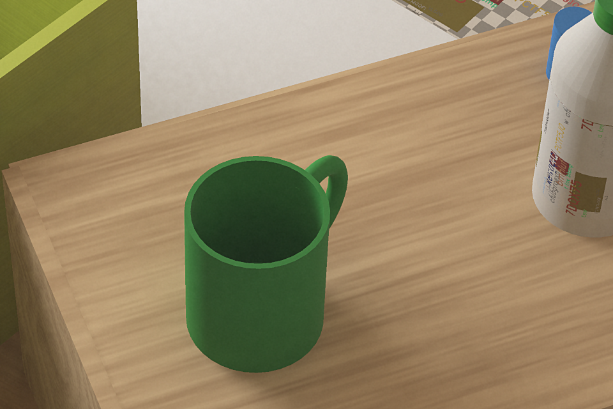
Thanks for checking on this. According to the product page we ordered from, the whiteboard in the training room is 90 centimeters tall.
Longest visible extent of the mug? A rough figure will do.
11 centimeters or so.

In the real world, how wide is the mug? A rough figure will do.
I'd estimate 7 centimeters.

